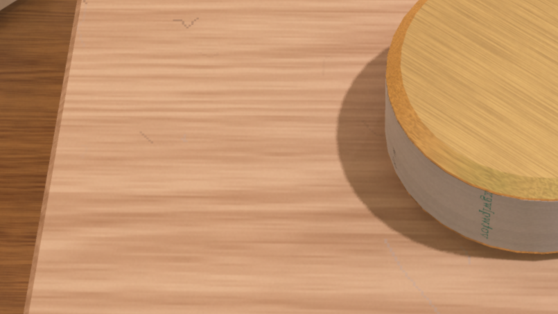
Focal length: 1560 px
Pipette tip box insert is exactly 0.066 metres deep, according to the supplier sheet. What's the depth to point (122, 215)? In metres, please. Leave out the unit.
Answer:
0.447
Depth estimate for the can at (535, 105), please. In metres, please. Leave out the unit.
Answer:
0.419
